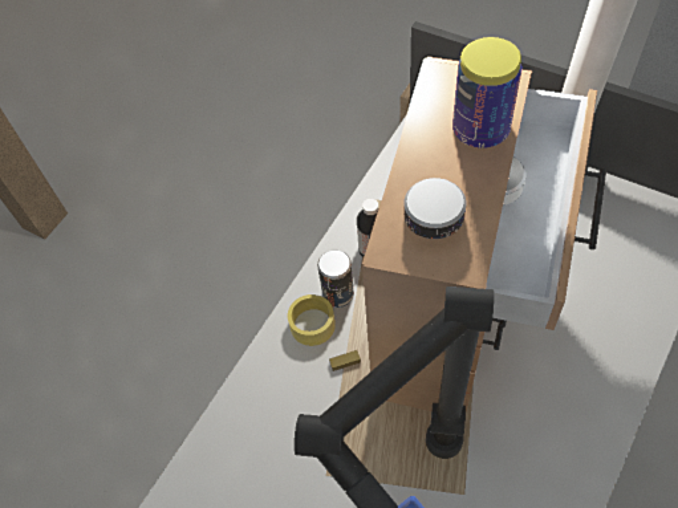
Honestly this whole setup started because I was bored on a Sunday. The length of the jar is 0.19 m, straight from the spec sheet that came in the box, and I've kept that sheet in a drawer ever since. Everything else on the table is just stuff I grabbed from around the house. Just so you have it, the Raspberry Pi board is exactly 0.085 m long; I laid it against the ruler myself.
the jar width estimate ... 0.105 m
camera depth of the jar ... 1.26 m
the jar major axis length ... 0.19 m
